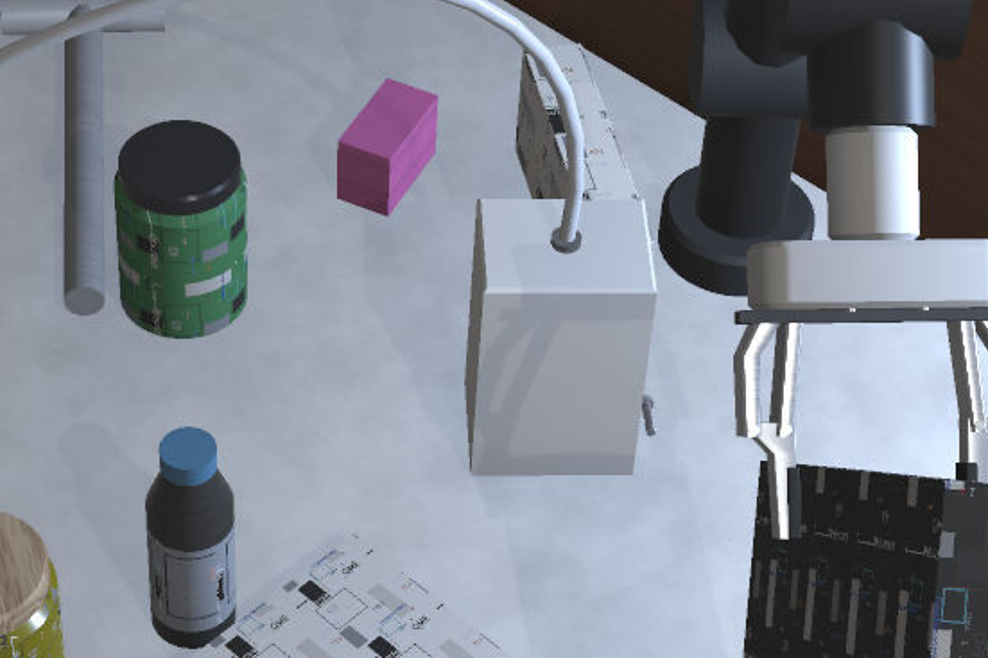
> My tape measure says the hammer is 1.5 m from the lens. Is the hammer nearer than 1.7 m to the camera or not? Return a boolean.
True
